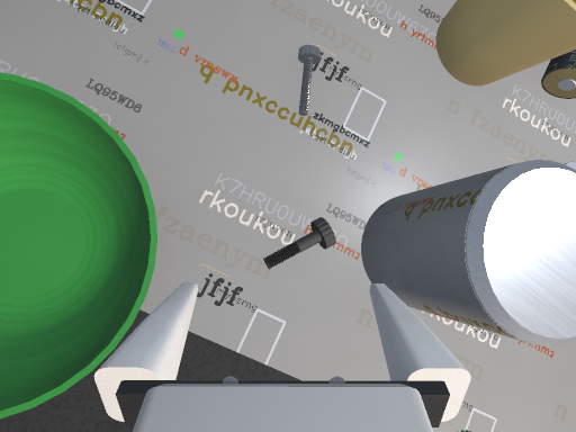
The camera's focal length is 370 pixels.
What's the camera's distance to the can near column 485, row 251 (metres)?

~0.137 m

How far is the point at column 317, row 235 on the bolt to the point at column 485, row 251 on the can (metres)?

~0.104 m

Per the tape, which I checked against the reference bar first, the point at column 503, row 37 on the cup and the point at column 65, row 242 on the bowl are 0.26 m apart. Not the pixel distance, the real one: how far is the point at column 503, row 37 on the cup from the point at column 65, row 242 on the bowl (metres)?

0.26 m

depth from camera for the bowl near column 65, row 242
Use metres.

~0.195 m

